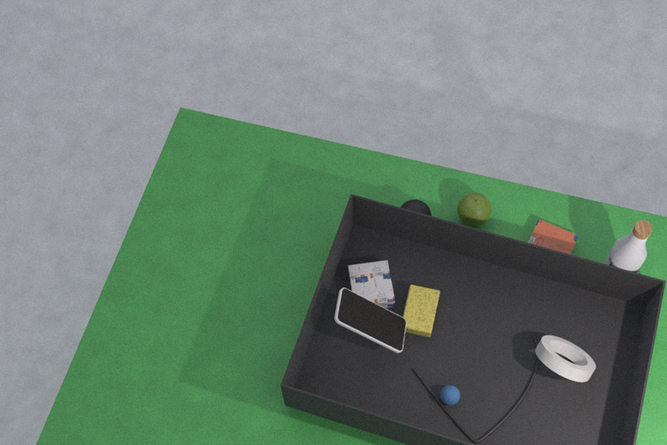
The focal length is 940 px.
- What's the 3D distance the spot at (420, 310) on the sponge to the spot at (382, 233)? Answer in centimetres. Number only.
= 19
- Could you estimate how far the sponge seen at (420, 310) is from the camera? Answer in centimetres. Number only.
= 178
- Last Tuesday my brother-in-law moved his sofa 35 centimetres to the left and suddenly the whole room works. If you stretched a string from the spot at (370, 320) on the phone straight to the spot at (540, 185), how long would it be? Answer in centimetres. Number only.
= 109
